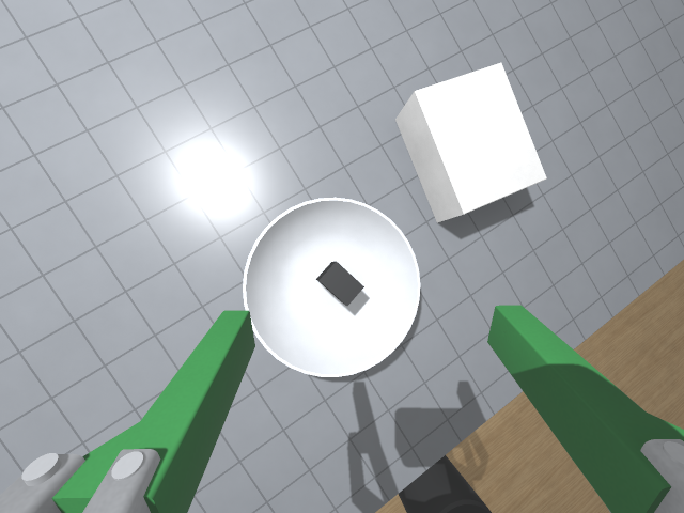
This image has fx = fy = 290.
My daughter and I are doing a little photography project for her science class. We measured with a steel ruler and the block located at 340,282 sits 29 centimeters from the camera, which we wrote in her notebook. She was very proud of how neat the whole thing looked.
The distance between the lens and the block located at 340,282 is 29 centimeters.
